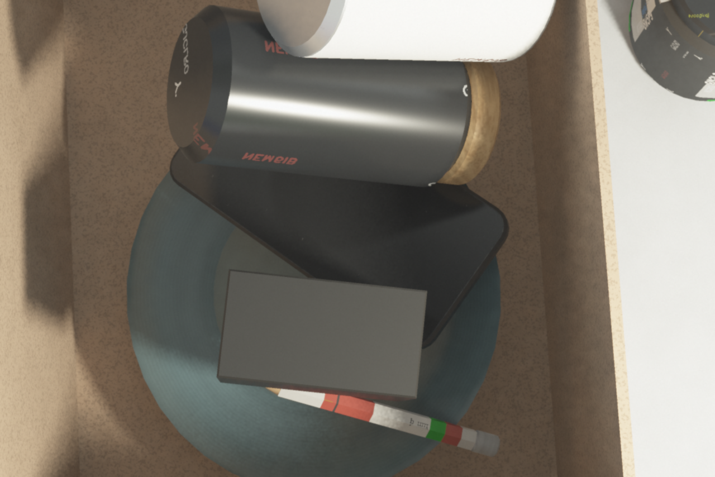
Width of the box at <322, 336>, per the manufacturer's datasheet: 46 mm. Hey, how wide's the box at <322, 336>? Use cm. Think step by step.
Physical size = 4.6 cm, as given
There's nothing to calculate: the width is 4.6 cm.
